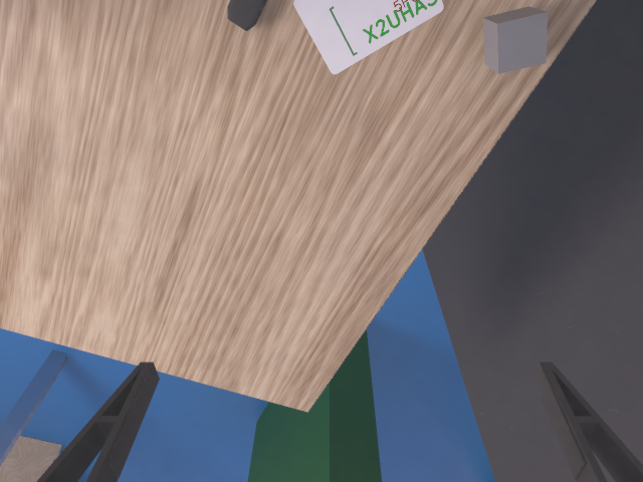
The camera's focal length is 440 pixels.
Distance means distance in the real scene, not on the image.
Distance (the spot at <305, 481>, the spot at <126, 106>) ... 107.6 centimetres
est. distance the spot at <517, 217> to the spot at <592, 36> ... 32.6 centimetres
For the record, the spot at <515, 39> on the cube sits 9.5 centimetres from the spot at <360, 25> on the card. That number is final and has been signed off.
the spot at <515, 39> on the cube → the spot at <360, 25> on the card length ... 9.5 centimetres
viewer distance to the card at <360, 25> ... 28 centimetres
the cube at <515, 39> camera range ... 25.6 centimetres
